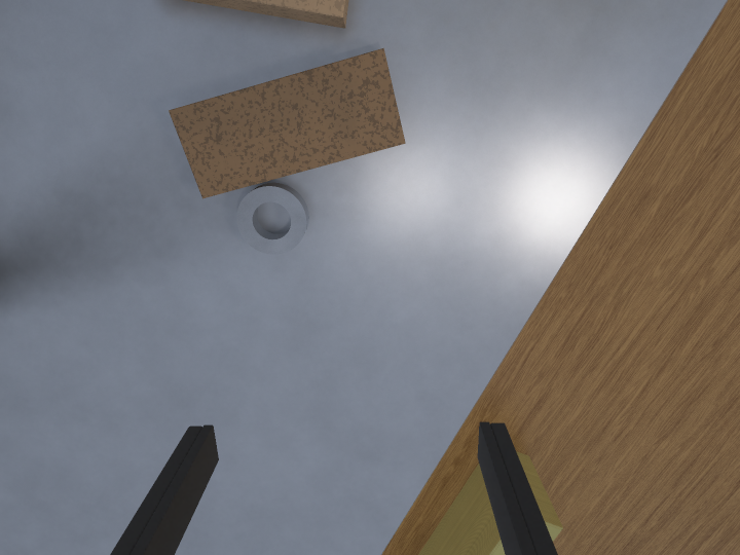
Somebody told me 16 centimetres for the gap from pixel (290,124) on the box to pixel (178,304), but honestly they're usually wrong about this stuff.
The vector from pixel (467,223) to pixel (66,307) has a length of 37.5 centimetres.
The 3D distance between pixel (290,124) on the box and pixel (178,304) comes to 20 centimetres.
